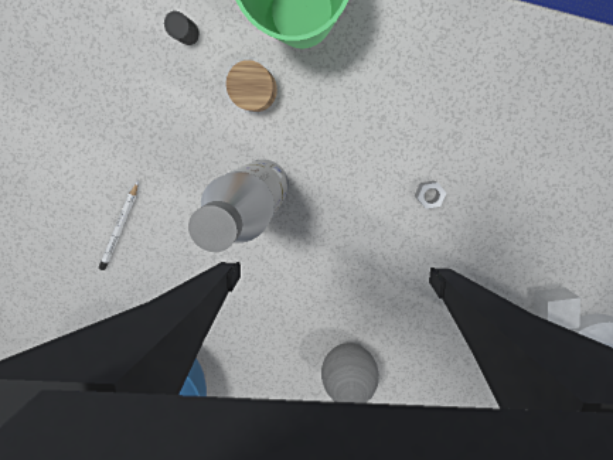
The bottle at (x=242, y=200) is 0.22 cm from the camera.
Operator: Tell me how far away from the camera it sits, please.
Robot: That 0.22 cm doesn't fit this picture. I'd estimate 0.216 m.
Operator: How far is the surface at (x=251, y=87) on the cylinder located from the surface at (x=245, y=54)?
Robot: 0.043 m
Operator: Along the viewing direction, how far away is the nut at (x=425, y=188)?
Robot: 0.321 m
